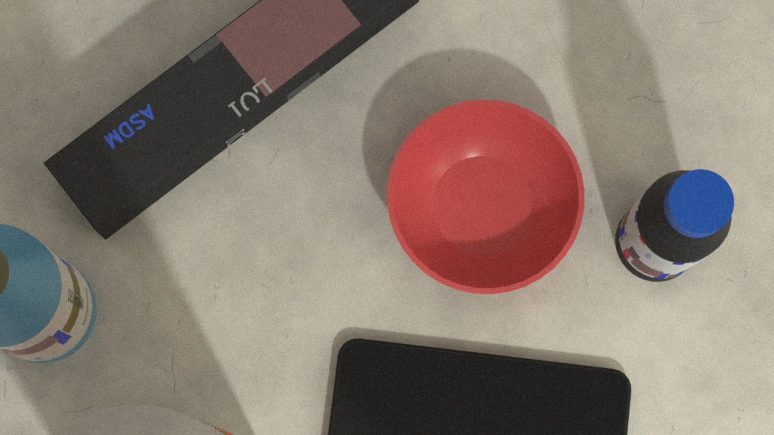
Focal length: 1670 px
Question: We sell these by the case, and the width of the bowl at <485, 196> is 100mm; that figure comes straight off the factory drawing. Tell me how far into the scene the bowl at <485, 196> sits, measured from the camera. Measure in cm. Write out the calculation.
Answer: Real size = 10.0 cm (from the question)
Opposite edges: (387, 196), (584, 196)
Apparent size = 584 - 387 = 197 px
Depth = focal length * real size / apparent size = 1670 * 10.0 / 197 = 84.8 cm
